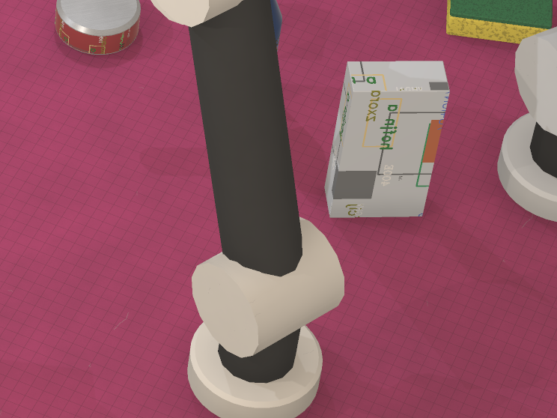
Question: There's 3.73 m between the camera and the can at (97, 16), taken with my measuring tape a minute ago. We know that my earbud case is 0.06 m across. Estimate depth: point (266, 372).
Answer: 3.33 m from the camera.

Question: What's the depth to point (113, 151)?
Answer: 3.63 m.

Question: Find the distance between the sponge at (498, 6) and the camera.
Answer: 3.83 m.

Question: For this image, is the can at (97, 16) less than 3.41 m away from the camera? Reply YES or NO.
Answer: NO

